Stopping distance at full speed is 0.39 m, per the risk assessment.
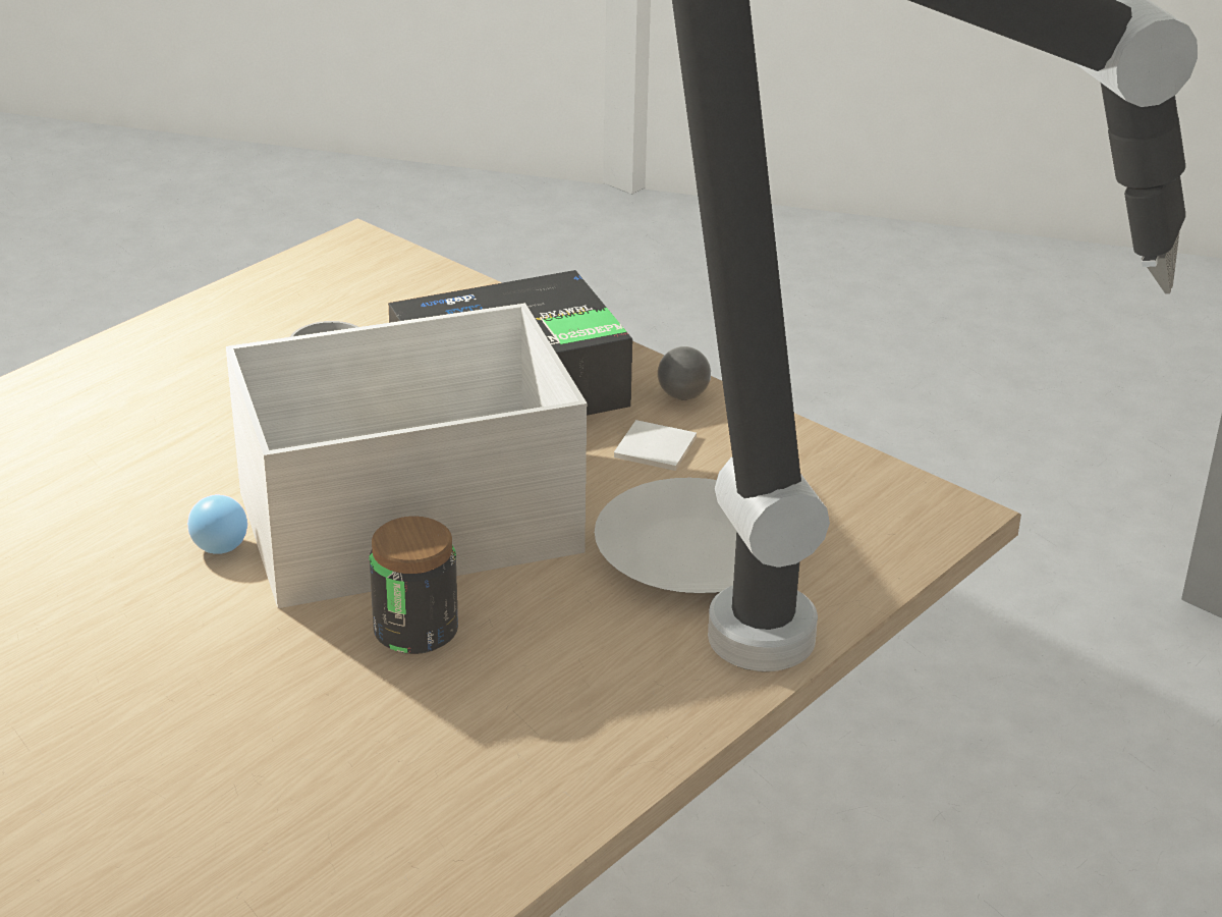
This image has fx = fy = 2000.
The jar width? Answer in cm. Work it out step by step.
Distance from the camera: about 178.0 cm
Endpoints: (371, 587), (456, 583)
Size in the image = sqrt((456 - 371)^2 + (587 - 583)^2) = 85 px
True size = distance from the camera * size in the image / focal length = 178.0 * 85 / 2000 = 7.6 cm
